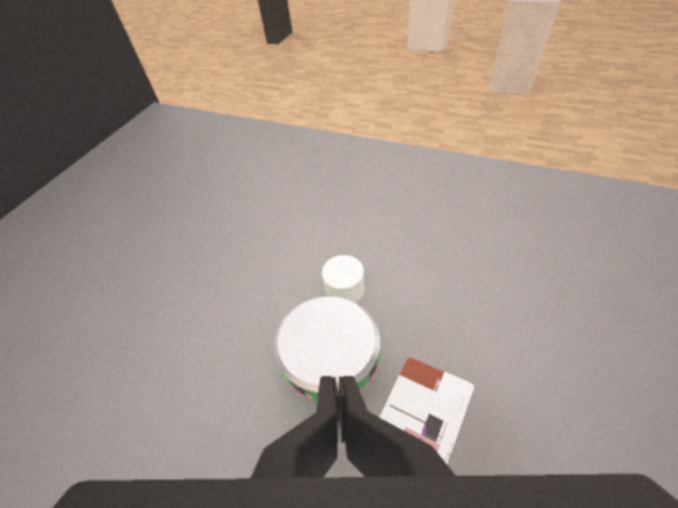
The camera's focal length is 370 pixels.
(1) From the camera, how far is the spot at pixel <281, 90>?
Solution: 2271 mm
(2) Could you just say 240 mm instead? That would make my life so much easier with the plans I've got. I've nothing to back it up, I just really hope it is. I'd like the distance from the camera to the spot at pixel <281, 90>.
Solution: 2271 mm
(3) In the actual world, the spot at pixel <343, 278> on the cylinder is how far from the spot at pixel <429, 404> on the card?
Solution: 124 mm
